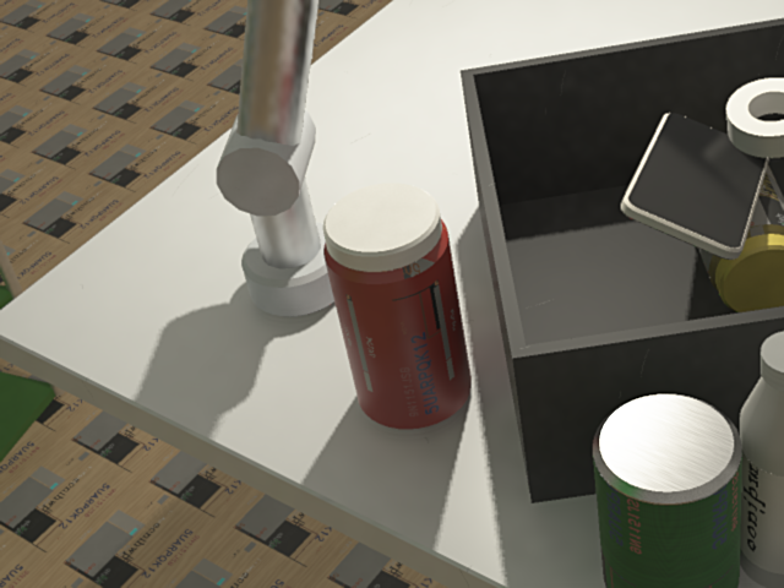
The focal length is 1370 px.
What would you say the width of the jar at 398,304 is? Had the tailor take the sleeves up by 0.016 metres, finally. 0.073 metres or so.
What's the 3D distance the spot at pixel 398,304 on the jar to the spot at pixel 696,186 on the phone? Around 0.208 metres.
